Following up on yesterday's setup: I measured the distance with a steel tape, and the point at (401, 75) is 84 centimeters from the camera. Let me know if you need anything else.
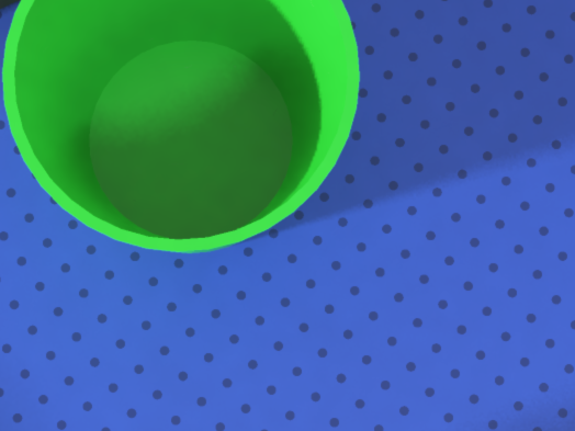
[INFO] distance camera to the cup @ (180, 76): 83.6 centimeters
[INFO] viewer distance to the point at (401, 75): 84 centimeters
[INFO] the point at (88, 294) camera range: 83.1 centimeters
